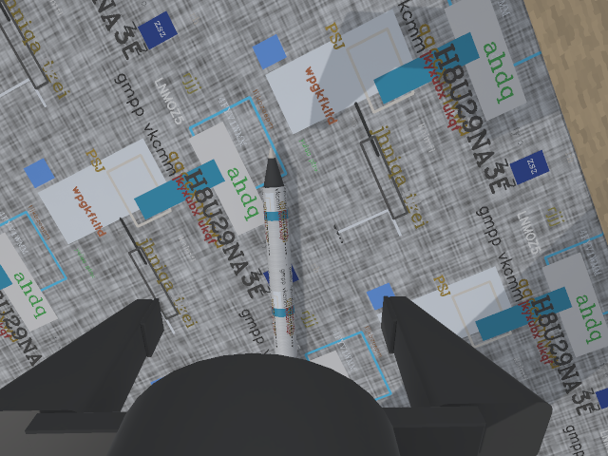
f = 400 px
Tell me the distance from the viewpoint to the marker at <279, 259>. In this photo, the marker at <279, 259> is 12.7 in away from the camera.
12.7 in
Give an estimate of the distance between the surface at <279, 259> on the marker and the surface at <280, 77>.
5.6 in
